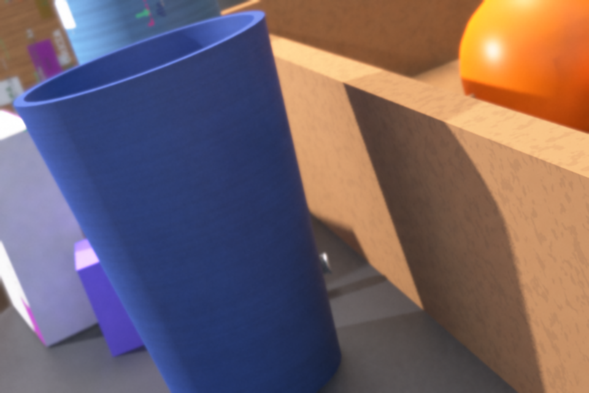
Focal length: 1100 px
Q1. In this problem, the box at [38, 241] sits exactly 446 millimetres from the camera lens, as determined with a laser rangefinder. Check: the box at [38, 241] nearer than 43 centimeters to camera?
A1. no

